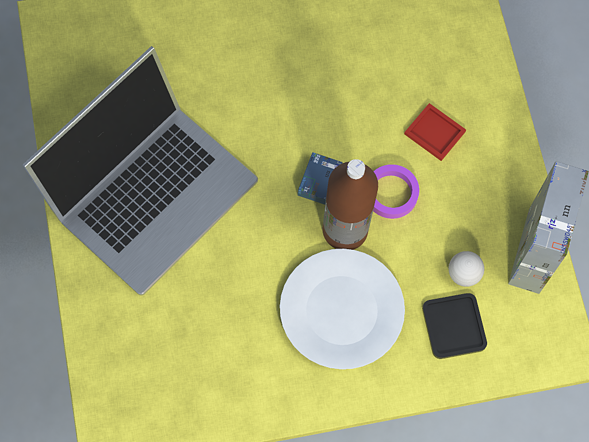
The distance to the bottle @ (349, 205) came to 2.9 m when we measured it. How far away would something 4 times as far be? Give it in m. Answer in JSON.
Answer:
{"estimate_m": 11.6}
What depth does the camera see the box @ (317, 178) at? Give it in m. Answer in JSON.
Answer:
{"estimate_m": 3.22}
